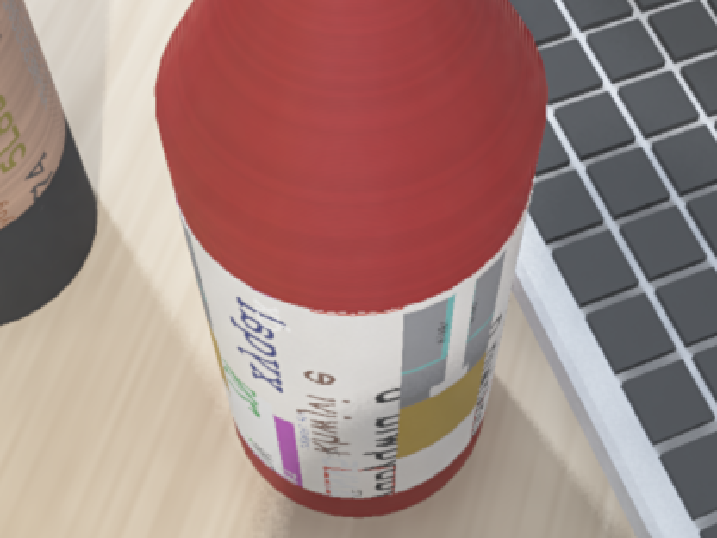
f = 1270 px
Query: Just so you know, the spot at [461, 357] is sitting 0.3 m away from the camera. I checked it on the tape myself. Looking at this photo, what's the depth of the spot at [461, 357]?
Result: 0.3 m
